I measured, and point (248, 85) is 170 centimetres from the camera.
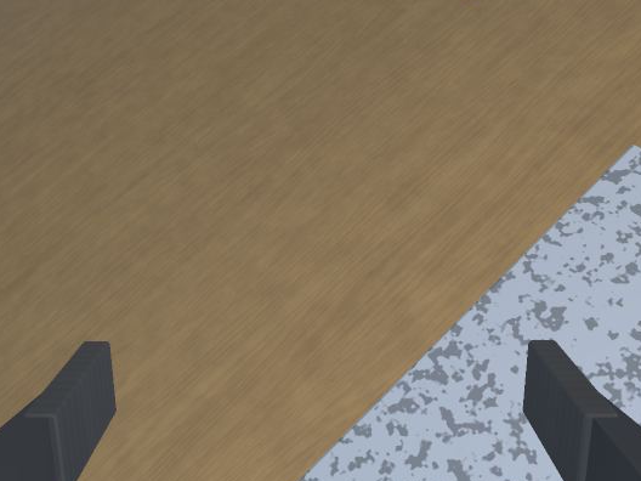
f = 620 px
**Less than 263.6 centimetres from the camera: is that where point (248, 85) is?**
Yes

